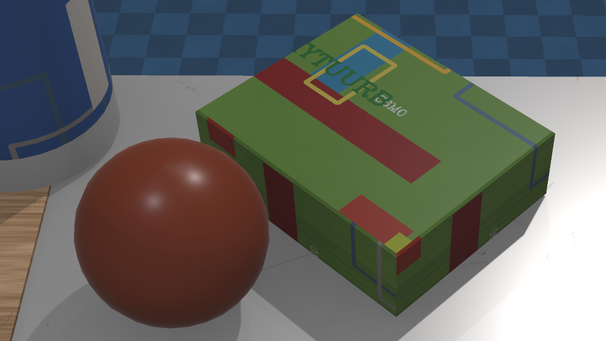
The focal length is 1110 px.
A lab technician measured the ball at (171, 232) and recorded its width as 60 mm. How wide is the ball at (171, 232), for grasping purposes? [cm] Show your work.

Actual span ≈ 6.0 cm (from the question)
Answer: 6.0 cm
